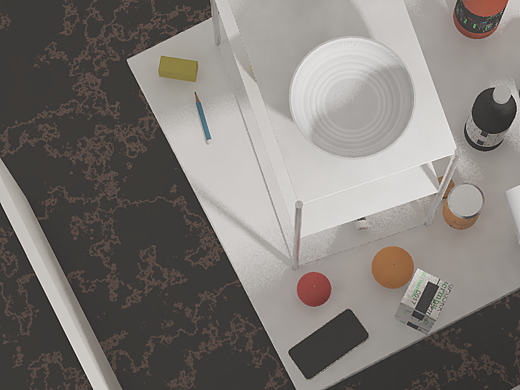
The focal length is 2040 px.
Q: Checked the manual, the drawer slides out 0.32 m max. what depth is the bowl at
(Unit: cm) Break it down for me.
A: Actual span ~ 19.1 cm
Edges: (307, 53), (396, 142)
Apparent span = sqrt((396 - 307)**2 + (142 - 53)**2) = 126 px
Depth = focal length * actual span / apparent span = 2040 * 19.1 / 126 = 309.2 cm
